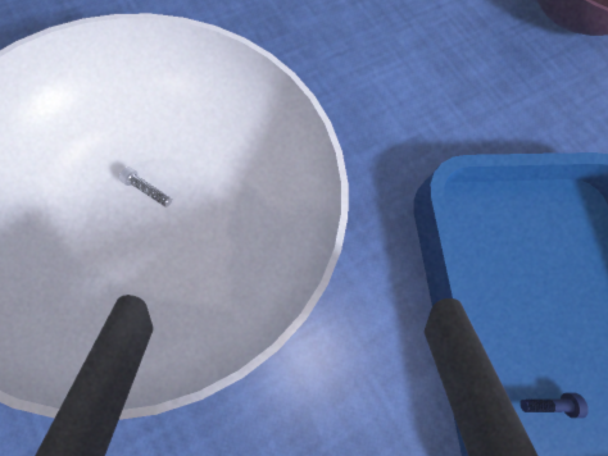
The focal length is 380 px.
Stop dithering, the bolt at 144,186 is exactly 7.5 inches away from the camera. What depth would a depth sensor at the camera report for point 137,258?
7.3 inches.
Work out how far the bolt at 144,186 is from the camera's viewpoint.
Depth: 7.5 inches.
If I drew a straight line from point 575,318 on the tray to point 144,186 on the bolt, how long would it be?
I get 9.4 inches.
